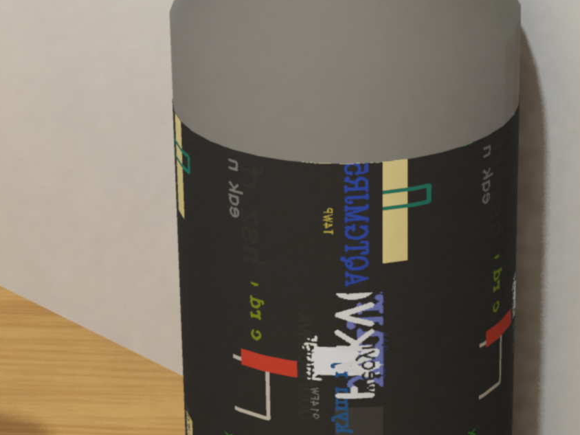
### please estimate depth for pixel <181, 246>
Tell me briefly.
Maybe 46.2 cm.

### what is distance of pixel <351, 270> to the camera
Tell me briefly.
Approximately 43.8 cm.

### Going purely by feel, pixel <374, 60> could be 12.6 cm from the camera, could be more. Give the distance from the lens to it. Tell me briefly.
42.3 cm or so.

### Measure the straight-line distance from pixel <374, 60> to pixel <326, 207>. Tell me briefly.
About 2.8 cm.

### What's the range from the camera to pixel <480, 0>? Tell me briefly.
43.4 cm from the camera.

